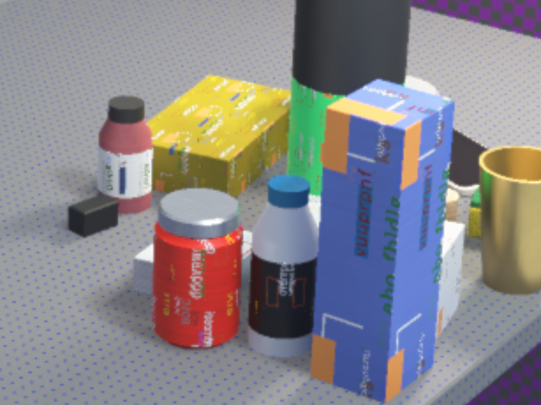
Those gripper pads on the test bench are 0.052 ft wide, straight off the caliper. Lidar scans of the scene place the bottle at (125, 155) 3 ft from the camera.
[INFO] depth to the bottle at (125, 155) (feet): 3
